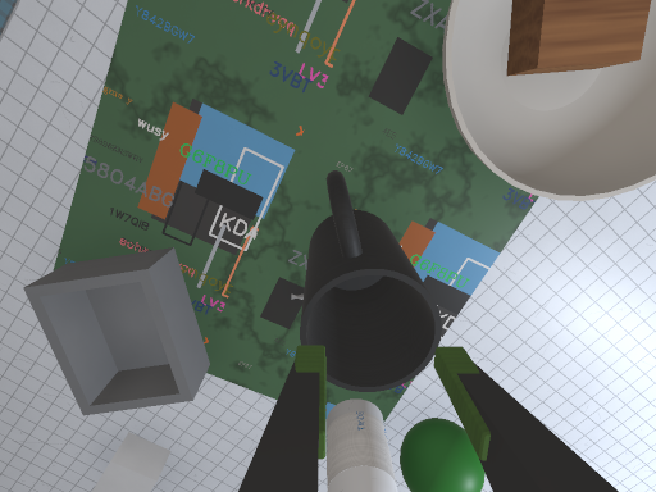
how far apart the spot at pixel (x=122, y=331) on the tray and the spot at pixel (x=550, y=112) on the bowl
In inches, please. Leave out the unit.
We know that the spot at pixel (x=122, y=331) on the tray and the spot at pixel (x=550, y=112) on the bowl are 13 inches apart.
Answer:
13
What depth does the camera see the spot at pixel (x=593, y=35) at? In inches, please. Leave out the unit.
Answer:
7
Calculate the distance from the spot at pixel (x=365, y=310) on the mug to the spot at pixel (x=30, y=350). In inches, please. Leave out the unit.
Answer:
10
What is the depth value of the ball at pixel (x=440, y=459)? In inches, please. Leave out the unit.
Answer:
10
